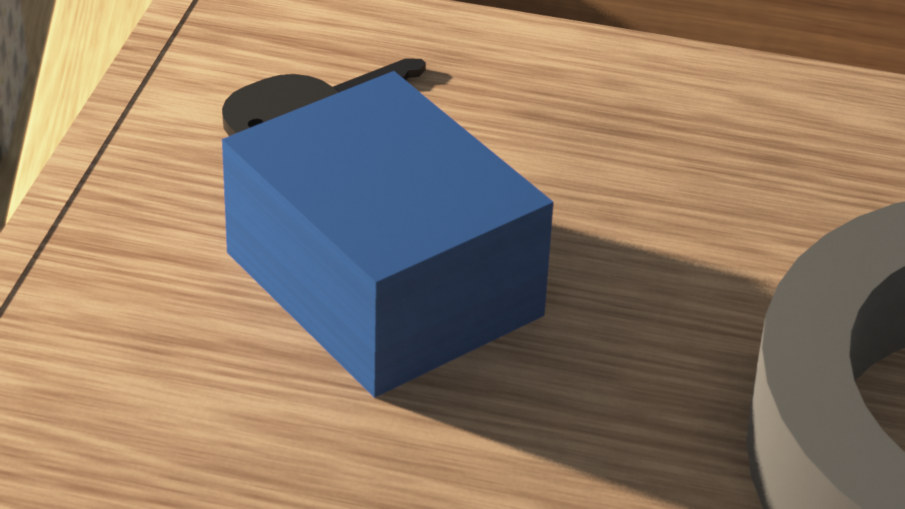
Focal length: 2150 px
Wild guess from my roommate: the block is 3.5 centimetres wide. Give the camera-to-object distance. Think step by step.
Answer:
Physical size ≈ 6.3 cm
Opposite edges: (277, 116), (501, 336)
Size in pixels = √((501 - 277)² + (336 - 116)²) = 314 px
Depth = focal length · physical size / size in pixels = 2150 · 6.3 / 314 = 43.1 cm
